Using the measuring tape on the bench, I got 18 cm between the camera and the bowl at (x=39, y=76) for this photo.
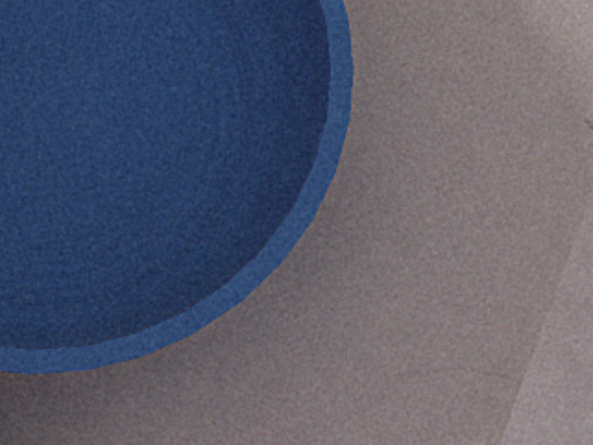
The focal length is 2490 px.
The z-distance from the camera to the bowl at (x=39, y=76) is 18 cm.
